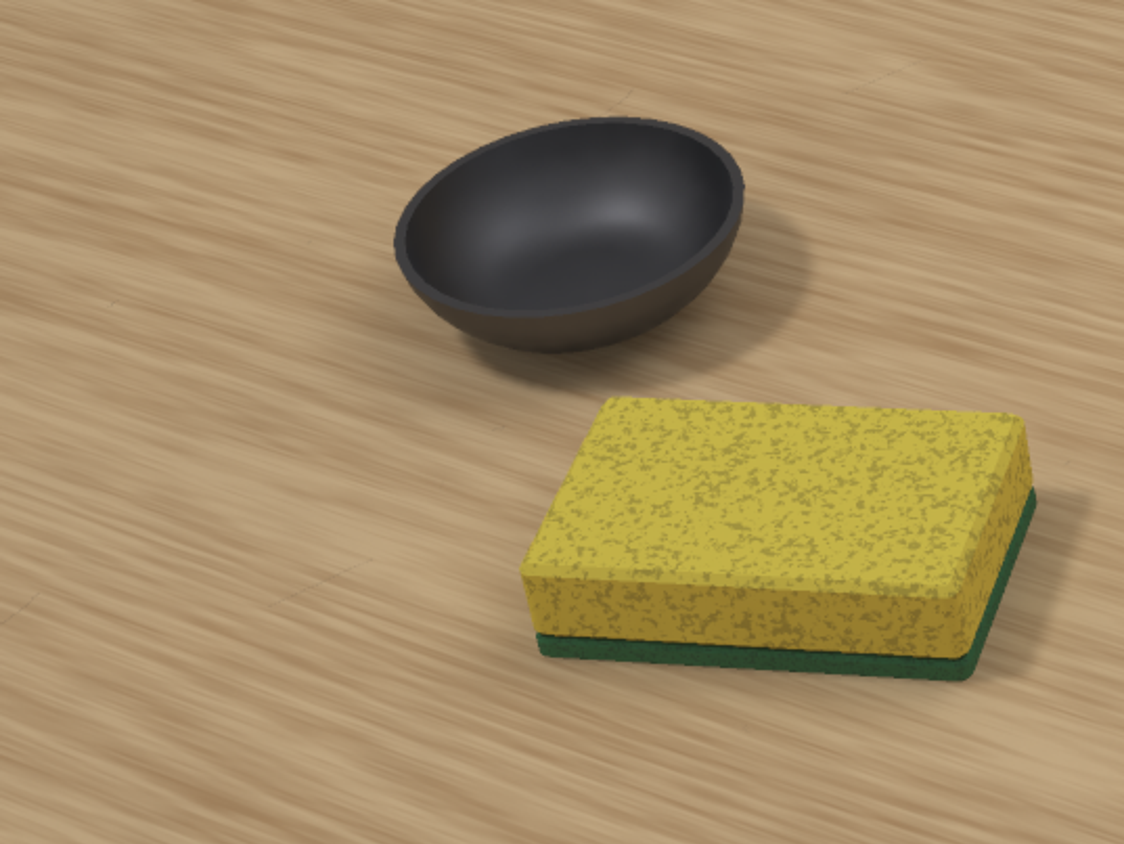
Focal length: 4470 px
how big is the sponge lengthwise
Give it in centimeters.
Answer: Around 11 cm.
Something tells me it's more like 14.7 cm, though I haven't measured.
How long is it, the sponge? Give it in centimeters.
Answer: Around 11 cm.
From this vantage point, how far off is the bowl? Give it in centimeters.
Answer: Around 116.9 cm.
